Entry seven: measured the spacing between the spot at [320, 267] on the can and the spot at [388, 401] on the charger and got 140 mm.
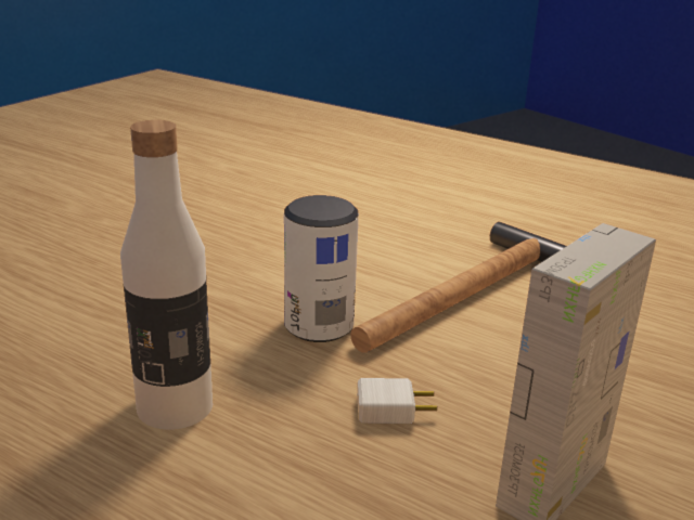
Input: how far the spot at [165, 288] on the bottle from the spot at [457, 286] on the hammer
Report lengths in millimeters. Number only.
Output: 336
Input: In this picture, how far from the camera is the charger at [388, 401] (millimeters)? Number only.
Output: 629
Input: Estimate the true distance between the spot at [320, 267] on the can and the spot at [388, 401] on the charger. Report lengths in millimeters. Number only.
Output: 140
